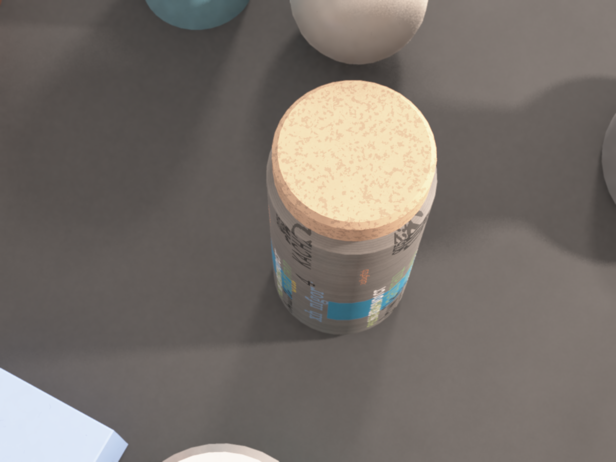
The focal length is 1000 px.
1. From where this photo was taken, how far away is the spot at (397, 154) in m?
0.343 meters or so.
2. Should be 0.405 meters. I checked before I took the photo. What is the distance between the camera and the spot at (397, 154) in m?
It's 0.405 meters.
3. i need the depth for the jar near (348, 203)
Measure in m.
0.397 meters from the camera.
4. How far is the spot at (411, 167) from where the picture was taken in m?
Depth: 0.403 meters.
